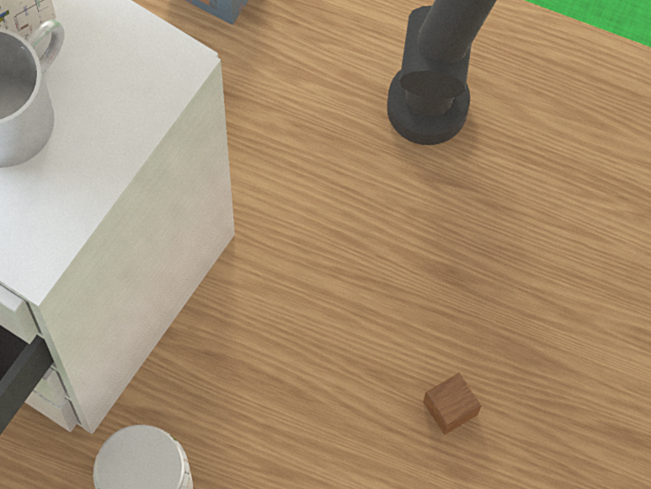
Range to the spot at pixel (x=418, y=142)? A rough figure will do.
1.9 m
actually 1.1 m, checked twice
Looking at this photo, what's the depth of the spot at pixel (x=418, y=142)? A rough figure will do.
1.1 m
